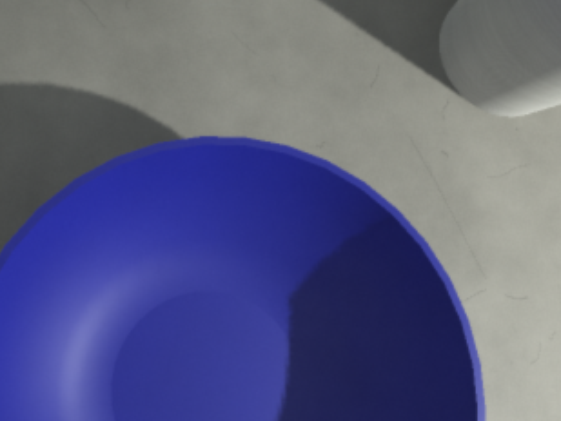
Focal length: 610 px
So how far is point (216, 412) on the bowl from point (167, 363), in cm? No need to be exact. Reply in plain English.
Between point (216, 412) on the bowl and point (167, 363), the distance is 3 cm.

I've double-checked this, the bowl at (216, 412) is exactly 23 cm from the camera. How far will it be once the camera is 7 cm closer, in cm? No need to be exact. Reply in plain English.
That would be 16 cm.

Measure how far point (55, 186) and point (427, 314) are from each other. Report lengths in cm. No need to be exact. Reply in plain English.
The straight-line distance between point (55, 186) and point (427, 314) is 15 cm.

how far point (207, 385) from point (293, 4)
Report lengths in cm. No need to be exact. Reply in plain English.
Between point (207, 385) and point (293, 4), the distance is 17 cm.

